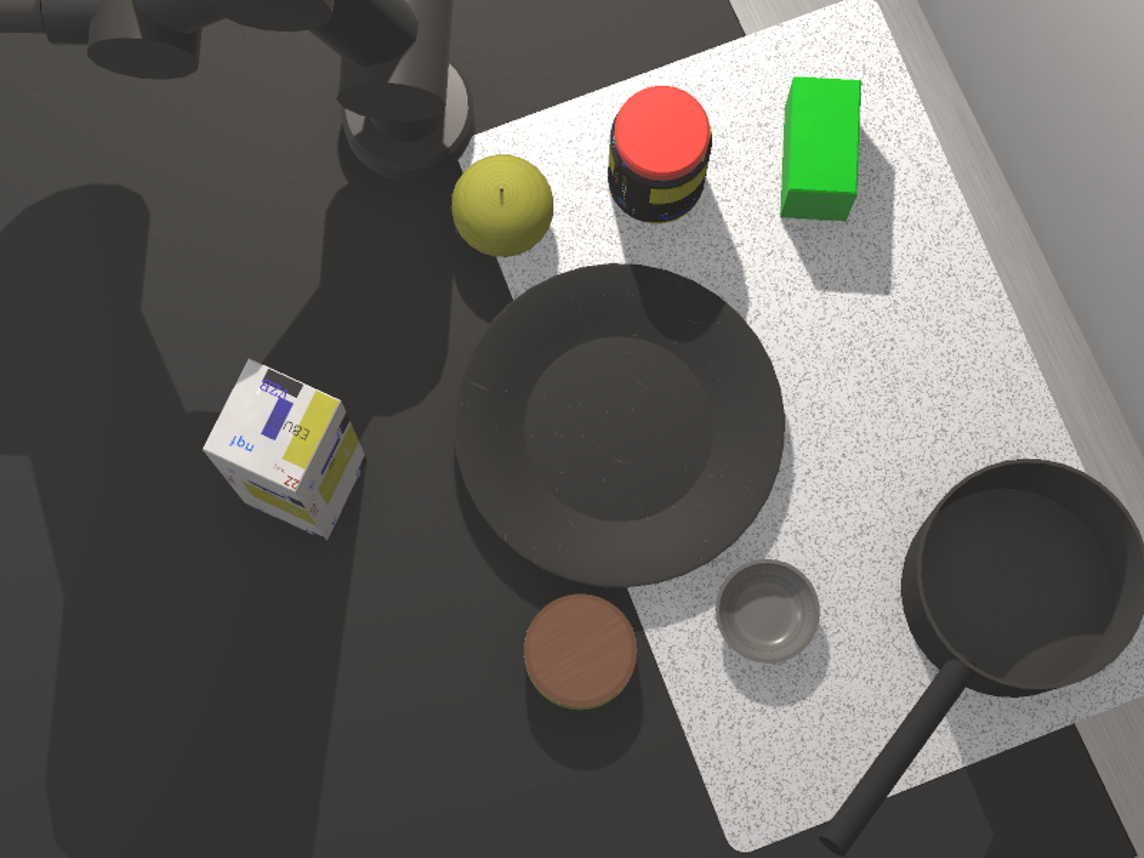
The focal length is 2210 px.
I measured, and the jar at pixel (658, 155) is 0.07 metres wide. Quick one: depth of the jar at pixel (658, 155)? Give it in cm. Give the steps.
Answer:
Physical size ≈ 7.0 cm (given)
Endpoints: (610, 151), (708, 157)
Size in the image = sqrt((708 - 610)^2 + (157 - 151)^2) = 98 px
Depth = focal length * physical size / size in the image = 2210 * 7.0 / 98 = 157.9 cm
